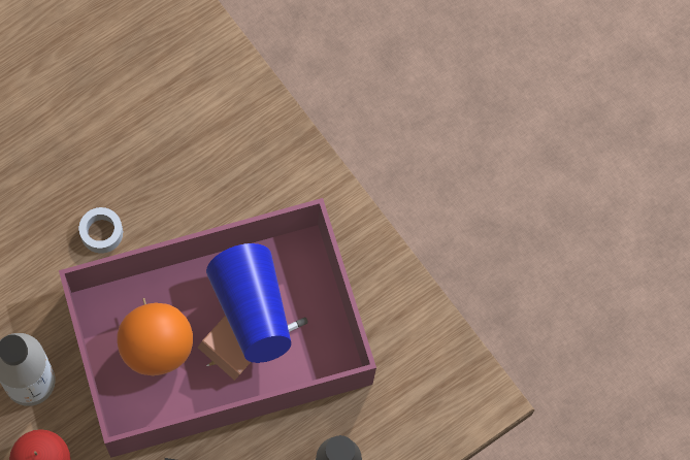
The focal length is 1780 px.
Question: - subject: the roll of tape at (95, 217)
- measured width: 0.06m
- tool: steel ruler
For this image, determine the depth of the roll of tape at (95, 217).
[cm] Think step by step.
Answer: Physical size ~ 6.0 cm (your figure)
Endpoints: (79, 230), (122, 230)
Size in the image = 122 - 79 = 43 px
Depth = focal length * physical size / size in the image = 1780 * 6.0 / 43 = 248.4 cm
